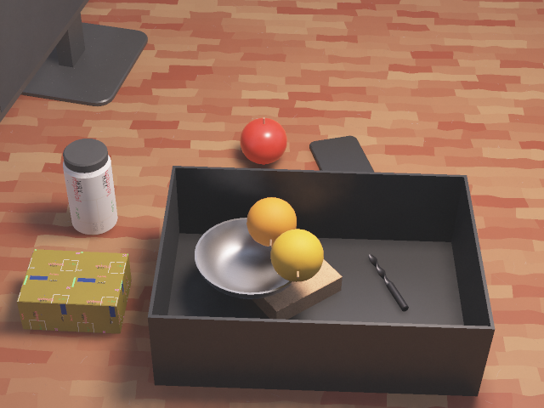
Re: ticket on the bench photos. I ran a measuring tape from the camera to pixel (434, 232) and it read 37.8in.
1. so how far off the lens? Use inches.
37.8
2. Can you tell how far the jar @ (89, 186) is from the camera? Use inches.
36.3
